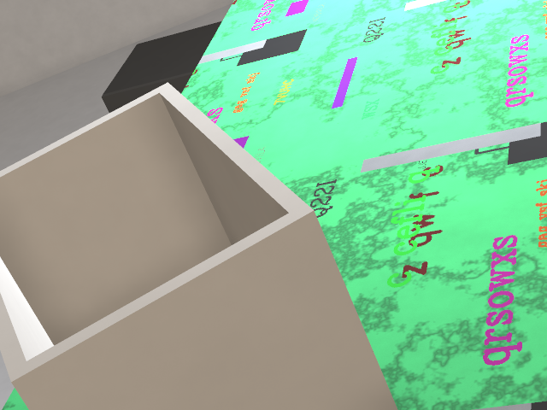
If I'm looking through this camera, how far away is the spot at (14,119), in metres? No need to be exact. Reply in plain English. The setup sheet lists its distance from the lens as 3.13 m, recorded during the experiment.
That's given as 3.13 m.
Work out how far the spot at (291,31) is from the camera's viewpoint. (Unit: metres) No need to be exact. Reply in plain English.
That's 1.08 m.
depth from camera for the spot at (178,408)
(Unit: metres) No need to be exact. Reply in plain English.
It's 0.52 m away.
